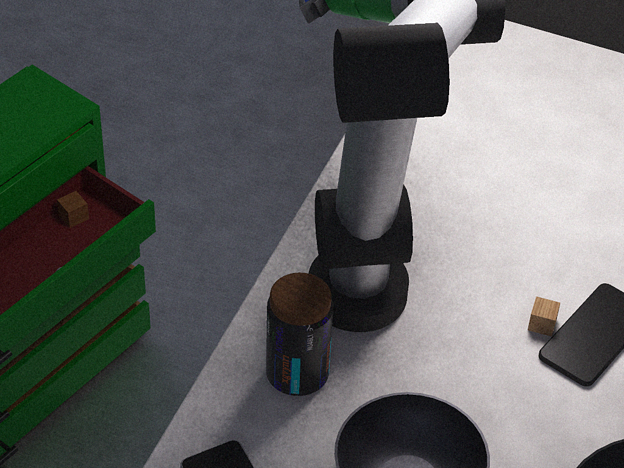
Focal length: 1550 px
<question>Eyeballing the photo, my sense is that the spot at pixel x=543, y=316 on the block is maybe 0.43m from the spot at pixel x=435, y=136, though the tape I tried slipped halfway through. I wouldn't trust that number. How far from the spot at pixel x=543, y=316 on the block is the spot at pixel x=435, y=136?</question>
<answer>0.35m</answer>
